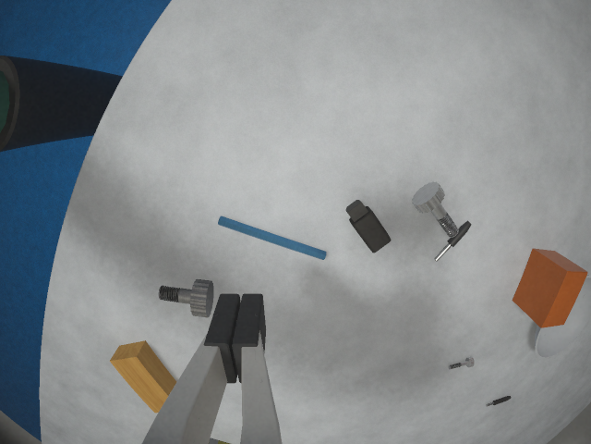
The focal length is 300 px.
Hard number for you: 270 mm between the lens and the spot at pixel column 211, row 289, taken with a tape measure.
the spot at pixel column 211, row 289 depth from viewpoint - 270 mm
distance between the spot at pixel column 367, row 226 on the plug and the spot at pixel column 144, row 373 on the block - 294 mm
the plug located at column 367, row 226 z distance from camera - 246 mm
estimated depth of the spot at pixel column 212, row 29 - 208 mm
